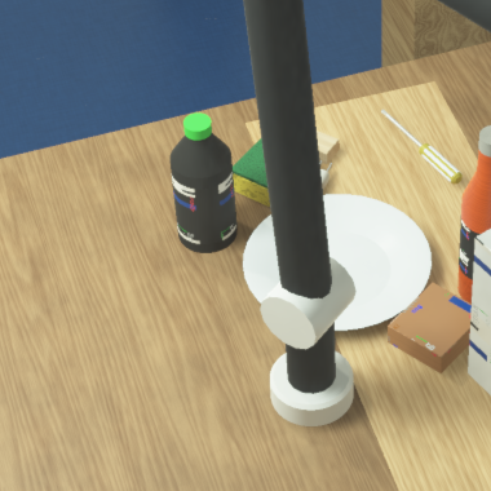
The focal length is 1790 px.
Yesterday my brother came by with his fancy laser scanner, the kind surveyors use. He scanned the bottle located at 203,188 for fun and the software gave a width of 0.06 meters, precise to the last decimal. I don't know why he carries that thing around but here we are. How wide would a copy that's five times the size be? 0.3 meters
